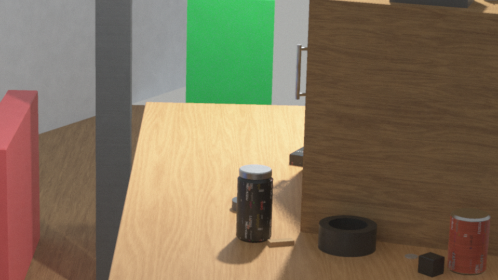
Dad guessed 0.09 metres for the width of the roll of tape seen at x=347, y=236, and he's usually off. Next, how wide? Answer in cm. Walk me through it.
Depth ≈ 273.7 cm
Edge pixels: (318, 234), (376, 237)
Size in pixels = √((376 − 318)² + (237 − 234)²) = 58 px
Focal length ≈ 1430 px
Real size = depth × size in pixels ÷ focal length = 273.7 × 58 ÷ 1430 = 11.1 cm
